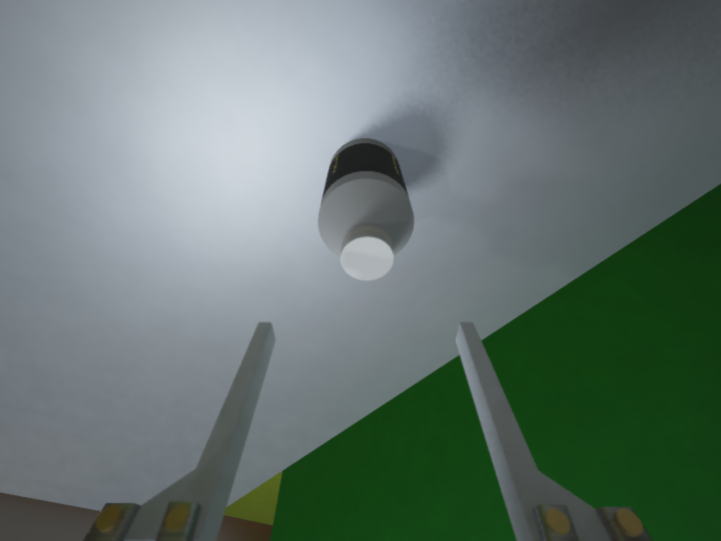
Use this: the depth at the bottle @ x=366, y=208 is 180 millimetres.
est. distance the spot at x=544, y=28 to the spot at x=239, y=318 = 388 millimetres
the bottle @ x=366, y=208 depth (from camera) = 180 millimetres
